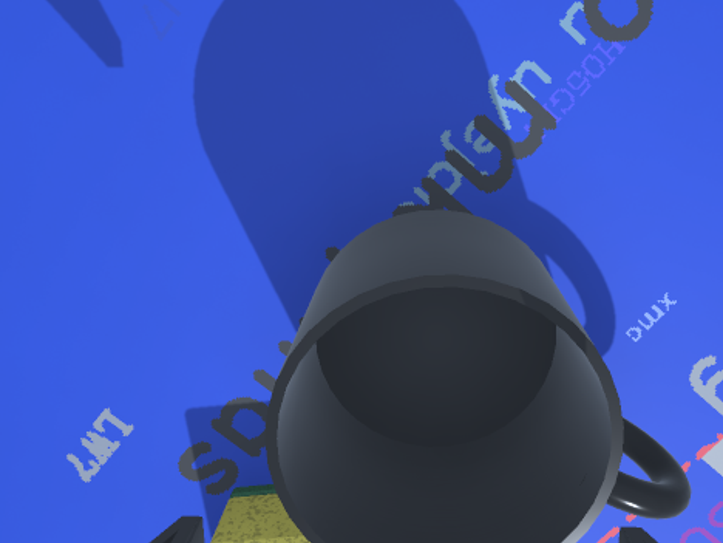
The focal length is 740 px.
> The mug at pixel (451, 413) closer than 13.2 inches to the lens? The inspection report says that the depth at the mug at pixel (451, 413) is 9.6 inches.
yes
